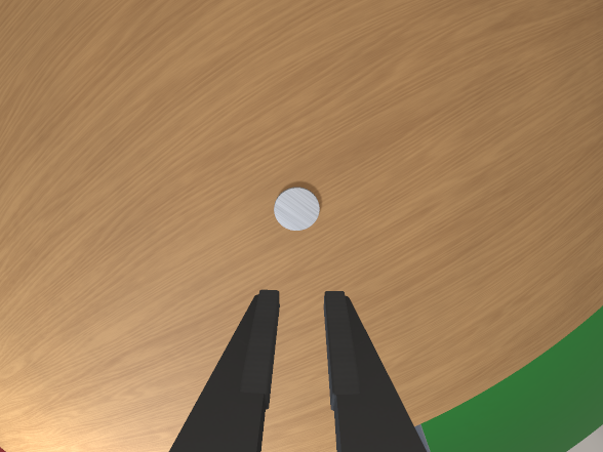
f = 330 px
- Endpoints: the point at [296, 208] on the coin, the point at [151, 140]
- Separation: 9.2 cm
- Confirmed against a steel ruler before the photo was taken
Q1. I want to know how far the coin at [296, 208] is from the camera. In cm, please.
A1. roughly 18.5 cm

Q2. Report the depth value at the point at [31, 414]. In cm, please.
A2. roughly 28 cm

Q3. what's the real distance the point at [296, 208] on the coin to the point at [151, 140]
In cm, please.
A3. 9.2 cm

